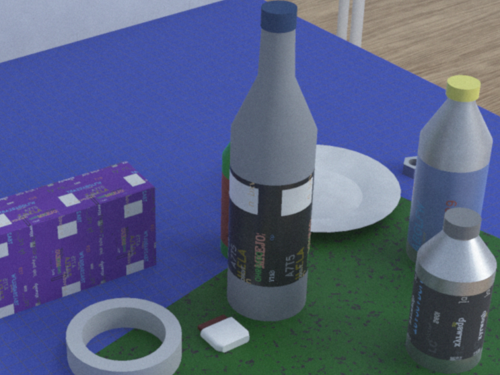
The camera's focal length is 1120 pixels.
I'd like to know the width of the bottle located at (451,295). 6.4 cm
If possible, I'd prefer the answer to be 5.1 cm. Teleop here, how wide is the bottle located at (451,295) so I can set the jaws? 6.4 cm
